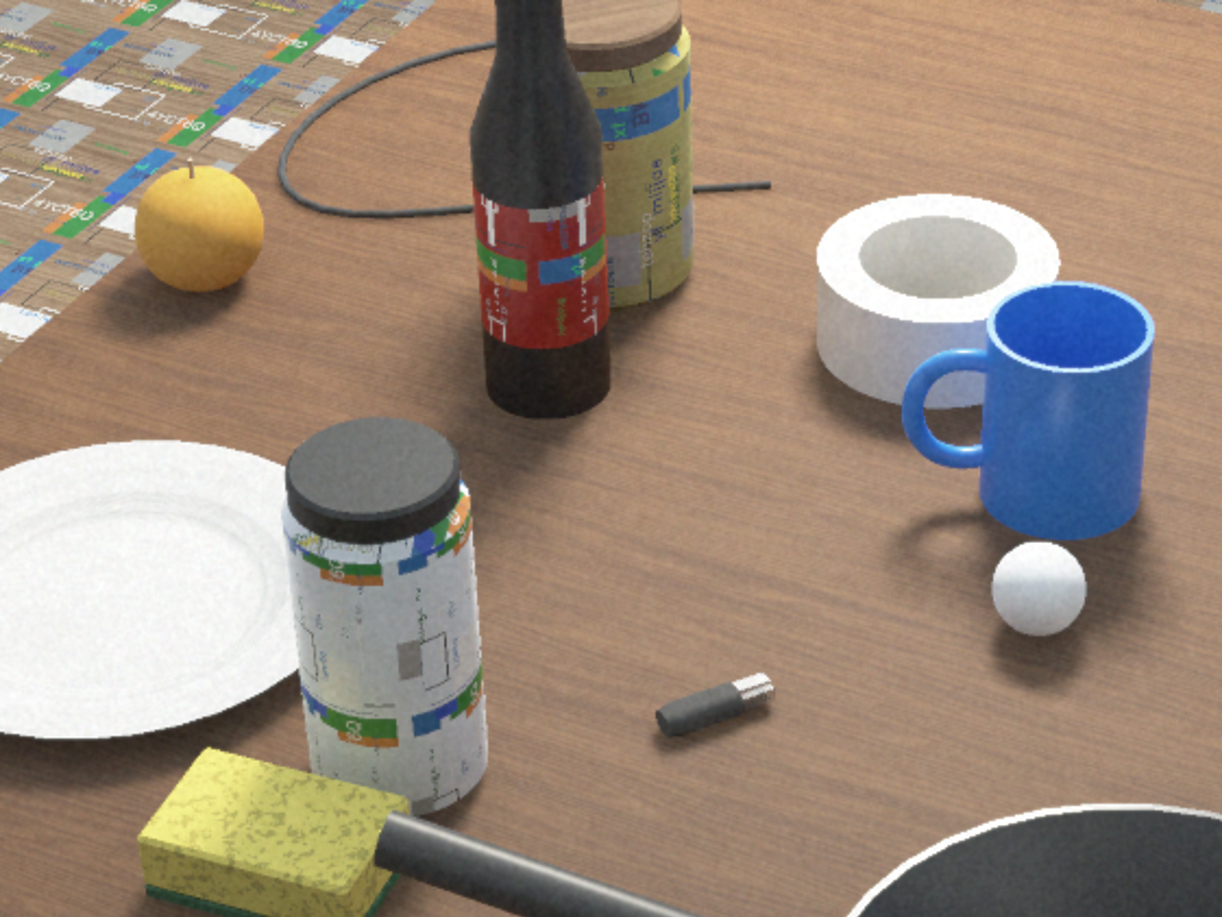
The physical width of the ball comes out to 4 cm.
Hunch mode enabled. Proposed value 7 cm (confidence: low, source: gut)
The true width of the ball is 4 cm.
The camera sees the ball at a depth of 132 cm.
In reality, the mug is 11 cm wide.
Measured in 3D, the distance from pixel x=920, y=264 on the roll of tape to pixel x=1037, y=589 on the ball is 28 cm.
